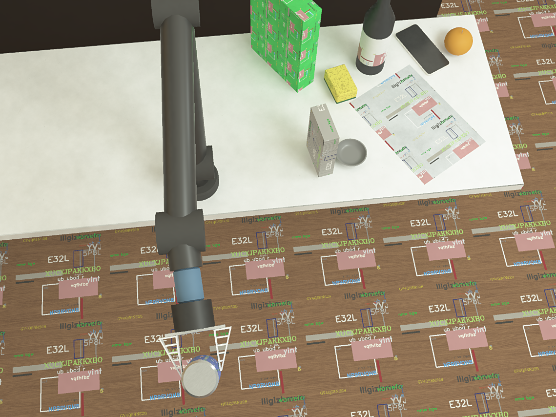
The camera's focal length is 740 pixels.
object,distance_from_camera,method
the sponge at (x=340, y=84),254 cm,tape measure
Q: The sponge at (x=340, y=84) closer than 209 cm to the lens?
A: No.
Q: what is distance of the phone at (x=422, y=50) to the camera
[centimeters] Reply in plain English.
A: The camera sees the phone at (x=422, y=50) at a depth of 266 cm.
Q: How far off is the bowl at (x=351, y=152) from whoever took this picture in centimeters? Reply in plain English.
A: The bowl at (x=351, y=152) sits 248 cm from the camera.
